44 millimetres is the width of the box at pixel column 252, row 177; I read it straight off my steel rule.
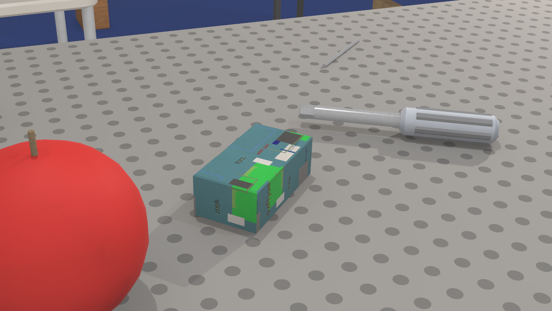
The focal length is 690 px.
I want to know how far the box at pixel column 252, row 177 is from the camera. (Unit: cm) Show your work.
Actual span = 4.4 cm (given)
Edges: (224, 149), (283, 203)
Span in the image = √((283 − 224)² + (203 − 149)²) = 80 px
Depth = focal length × actual span ÷ span in the image = 690 × 4.4 ÷ 80 = 38.0 cm
